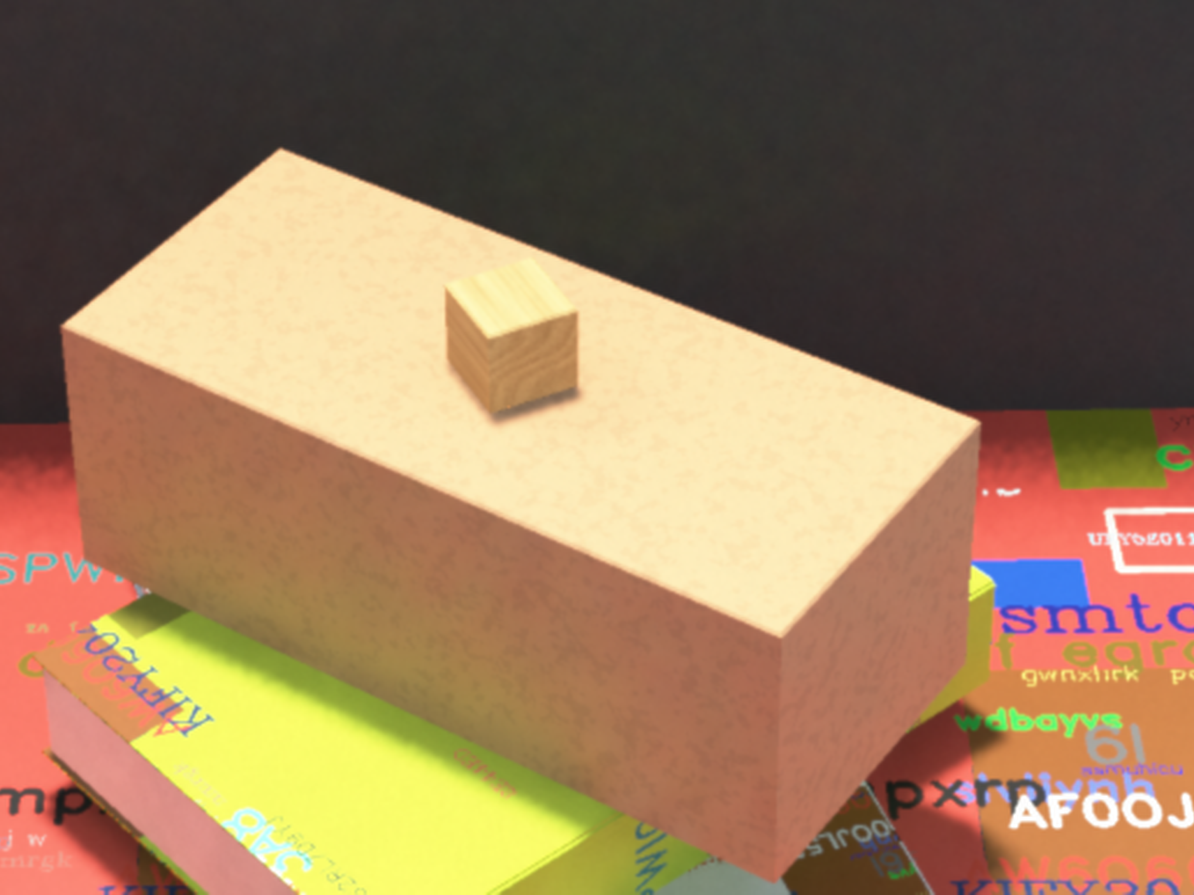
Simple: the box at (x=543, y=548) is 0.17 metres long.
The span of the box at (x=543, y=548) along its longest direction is 0.17 metres.
